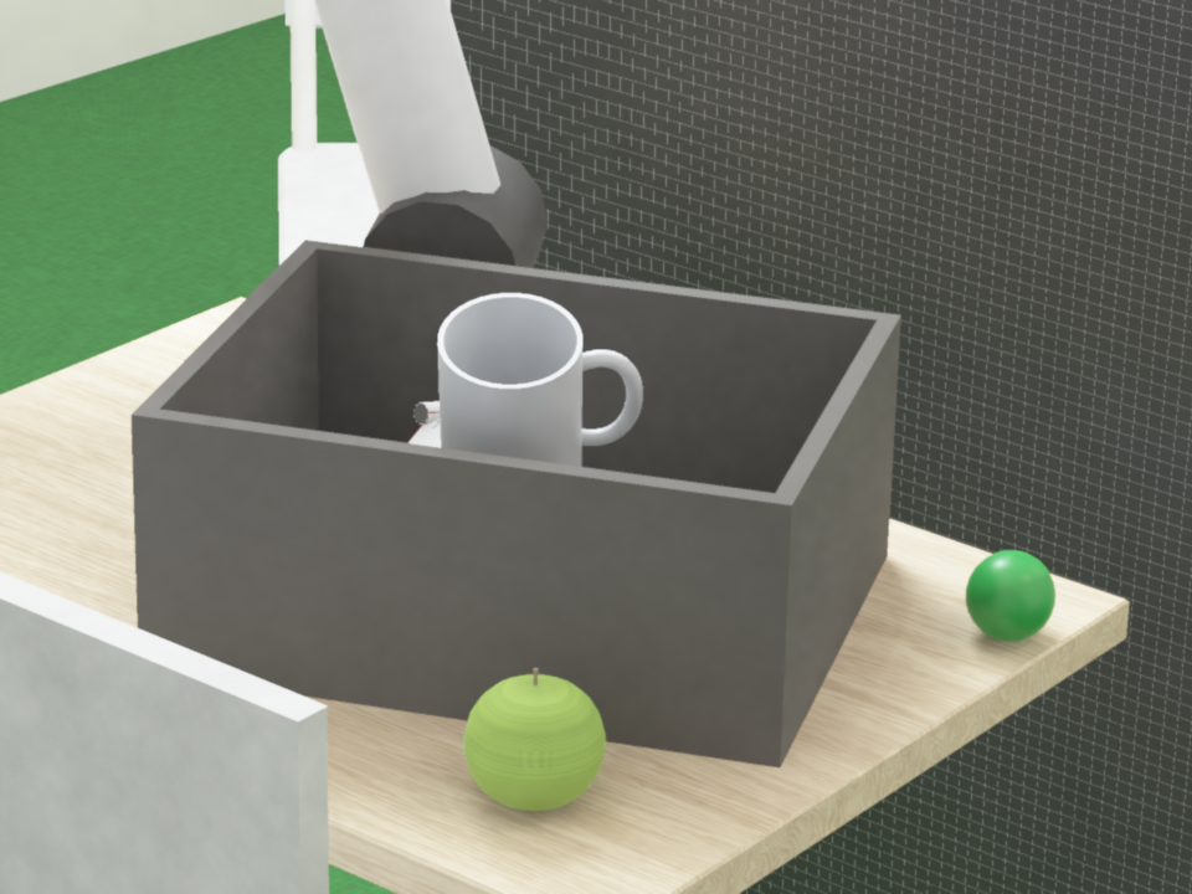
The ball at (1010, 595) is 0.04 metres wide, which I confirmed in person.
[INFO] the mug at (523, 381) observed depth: 1.78 metres
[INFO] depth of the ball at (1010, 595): 1.8 metres
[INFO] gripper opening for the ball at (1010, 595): 0.04 metres
